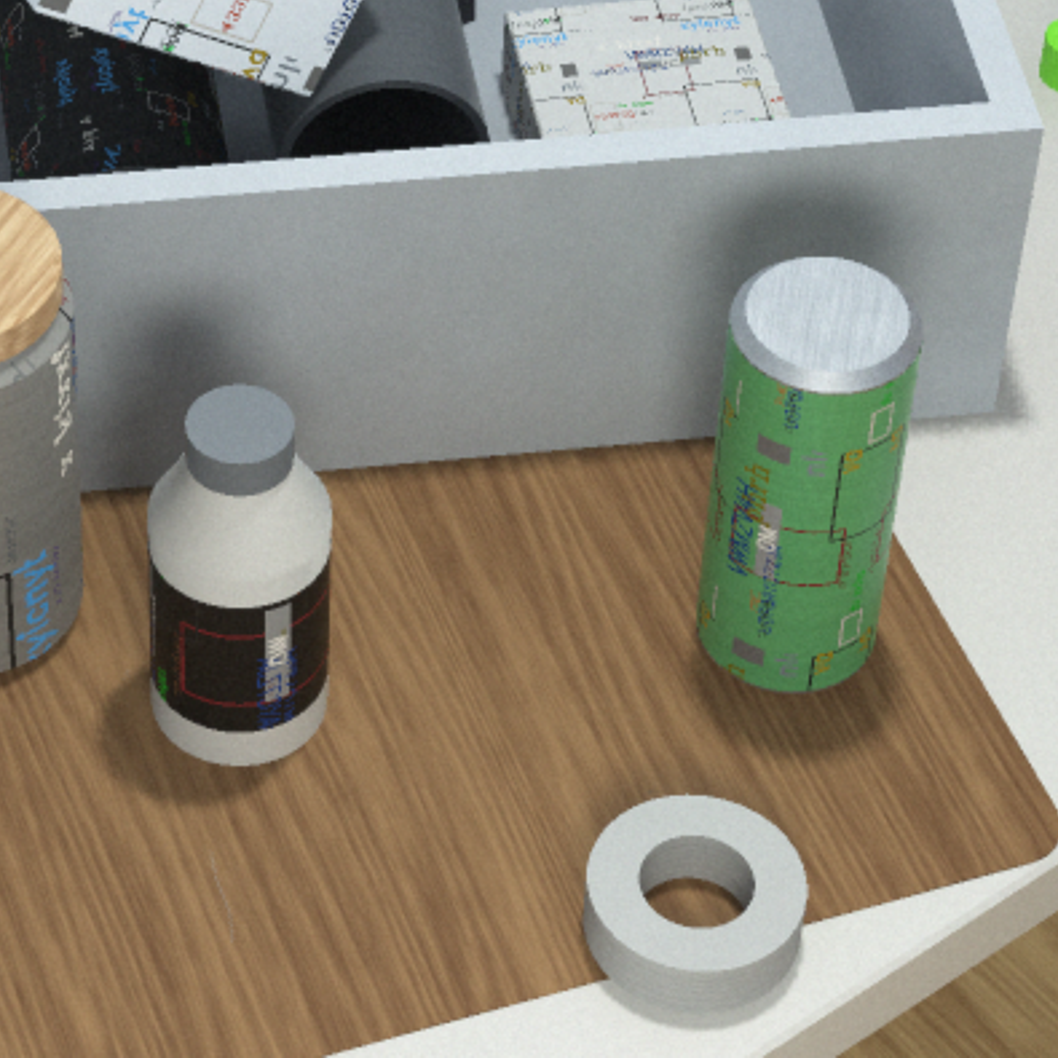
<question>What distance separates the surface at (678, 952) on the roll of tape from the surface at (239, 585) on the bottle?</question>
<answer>6.1 inches</answer>
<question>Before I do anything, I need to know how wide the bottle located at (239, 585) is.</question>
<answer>2 inches</answer>
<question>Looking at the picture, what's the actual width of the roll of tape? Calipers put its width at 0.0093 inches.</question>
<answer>About 2.4 inches, going by the photo. Is 0.0093 inches a typo?</answer>
